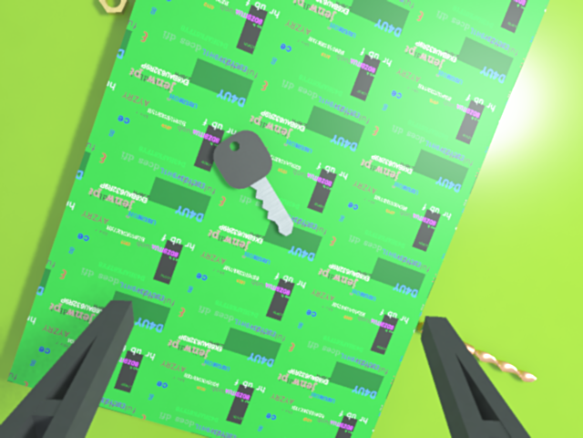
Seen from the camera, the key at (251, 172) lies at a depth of 21.4 centimetres.
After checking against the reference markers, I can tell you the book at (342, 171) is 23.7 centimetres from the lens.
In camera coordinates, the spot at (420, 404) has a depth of 27.4 centimetres.
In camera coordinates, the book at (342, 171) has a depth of 23.7 centimetres.
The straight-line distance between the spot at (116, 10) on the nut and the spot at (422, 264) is 18.1 centimetres.
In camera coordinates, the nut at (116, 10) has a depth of 22.3 centimetres.
